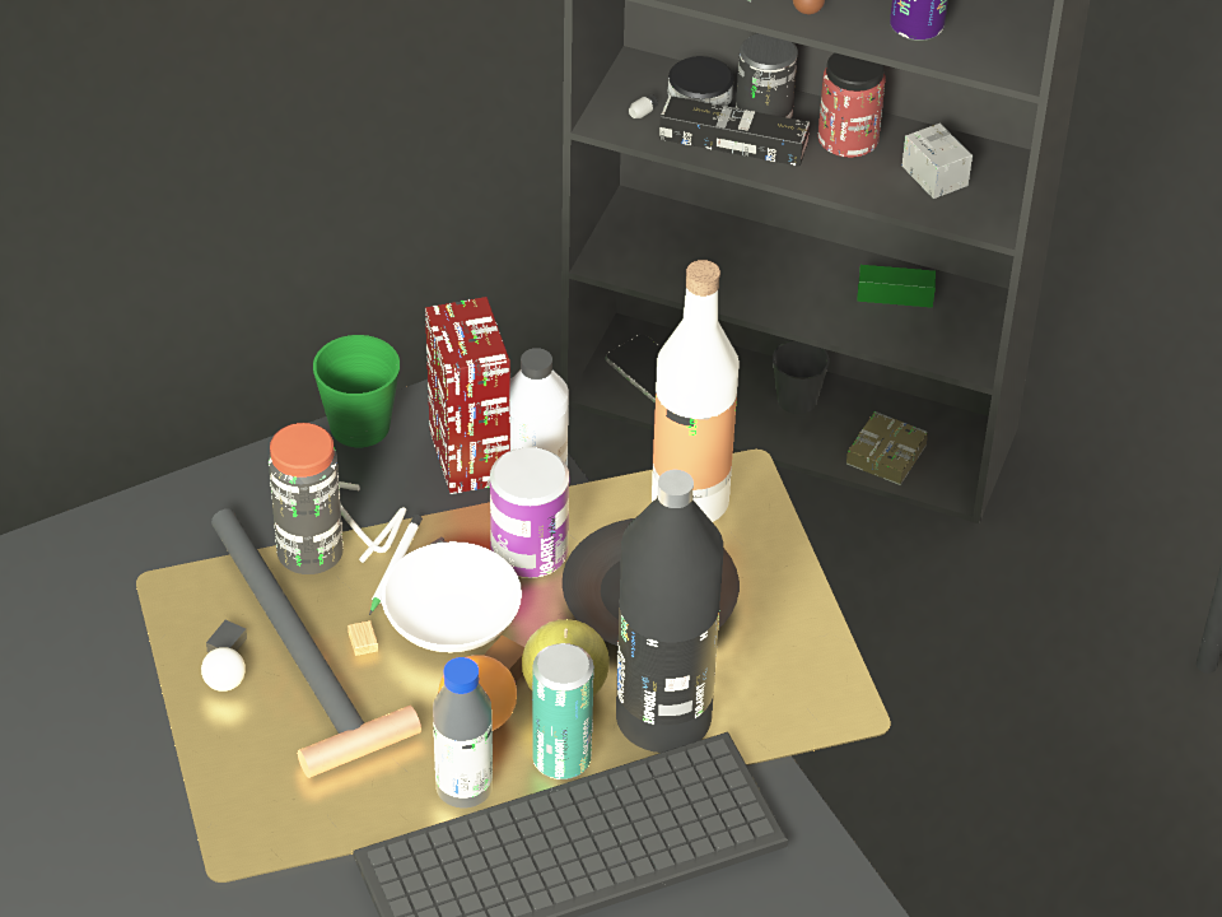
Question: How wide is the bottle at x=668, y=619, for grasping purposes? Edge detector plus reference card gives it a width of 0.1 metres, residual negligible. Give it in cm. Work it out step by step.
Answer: Real size = 10.0 cm (your figure)
So the width is 10.0 cm.
